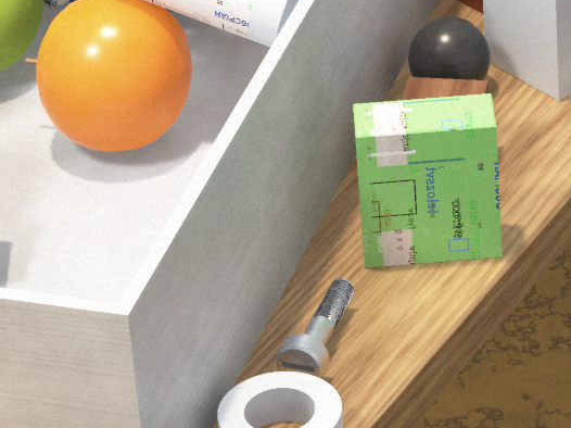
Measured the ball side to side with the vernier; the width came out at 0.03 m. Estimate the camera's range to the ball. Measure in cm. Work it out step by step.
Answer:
Physical size ≈ 3.0 cm (given)
Opposite edges: (411, 45), (489, 49)
Size in the image = sqrt((489 - 411)^2 + (49 - 45)^2) = 78 px
Focal length ≈ 3270 px
Distance = focal length * physical size / size in the image = 3270 * 3.0 / 78 = 125.8 cm
